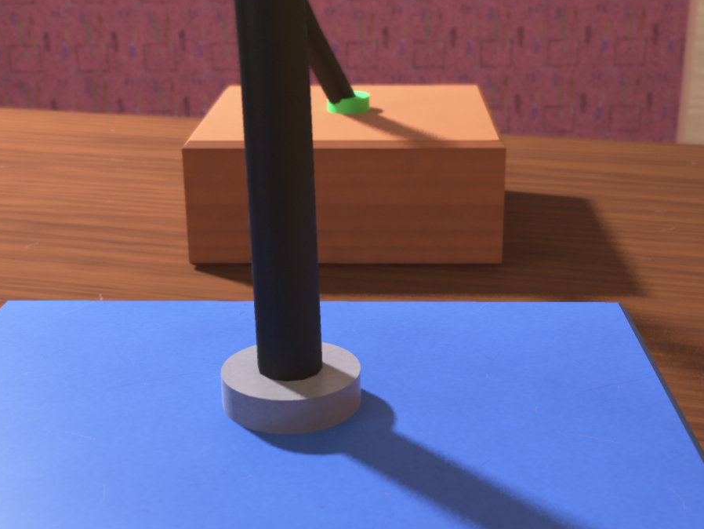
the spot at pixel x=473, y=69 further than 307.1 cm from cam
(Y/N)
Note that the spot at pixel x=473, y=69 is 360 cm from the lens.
Y
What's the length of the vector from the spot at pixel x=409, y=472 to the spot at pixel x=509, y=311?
6.3 cm
